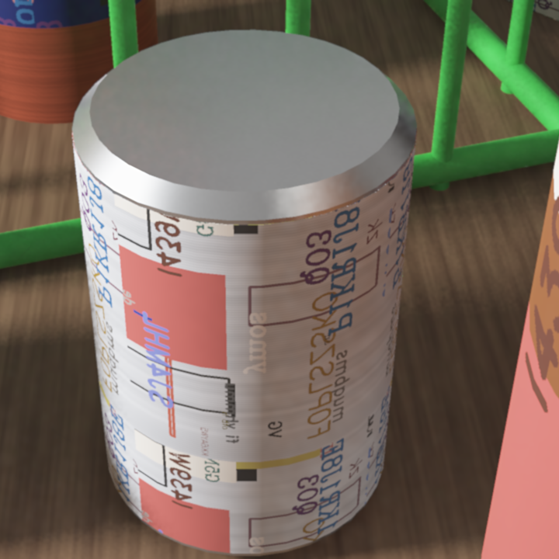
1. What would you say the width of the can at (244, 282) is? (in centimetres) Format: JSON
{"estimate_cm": 7}
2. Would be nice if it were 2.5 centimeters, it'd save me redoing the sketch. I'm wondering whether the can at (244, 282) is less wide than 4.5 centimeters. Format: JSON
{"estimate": false}
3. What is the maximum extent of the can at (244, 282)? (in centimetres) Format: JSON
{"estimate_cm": 12.6}
